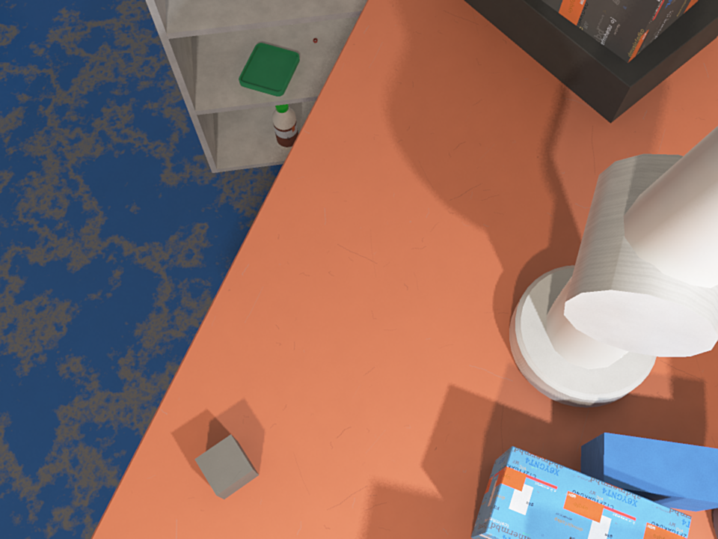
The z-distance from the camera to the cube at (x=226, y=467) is 55.4 cm.
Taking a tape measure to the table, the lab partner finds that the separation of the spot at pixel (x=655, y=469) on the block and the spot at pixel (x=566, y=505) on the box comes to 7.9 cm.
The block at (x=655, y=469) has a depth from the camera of 52.4 cm.
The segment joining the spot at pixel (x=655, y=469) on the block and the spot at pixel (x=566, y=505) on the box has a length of 7.9 cm.
